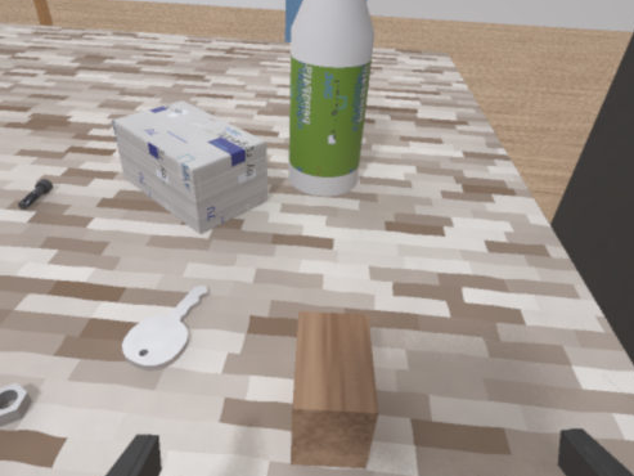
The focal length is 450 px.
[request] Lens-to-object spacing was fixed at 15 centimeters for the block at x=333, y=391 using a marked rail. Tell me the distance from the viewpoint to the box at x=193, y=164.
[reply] ~24.6 centimeters
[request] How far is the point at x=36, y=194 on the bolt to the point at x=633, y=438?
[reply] ~33.6 centimeters
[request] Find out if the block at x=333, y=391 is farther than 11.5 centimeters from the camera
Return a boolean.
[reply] true
